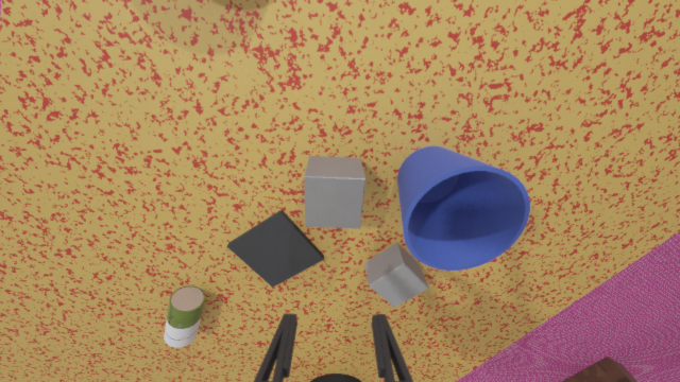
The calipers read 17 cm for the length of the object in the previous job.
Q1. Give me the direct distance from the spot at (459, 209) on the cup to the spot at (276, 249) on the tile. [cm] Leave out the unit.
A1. 17.4

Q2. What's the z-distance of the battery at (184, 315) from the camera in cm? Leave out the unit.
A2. 26.9

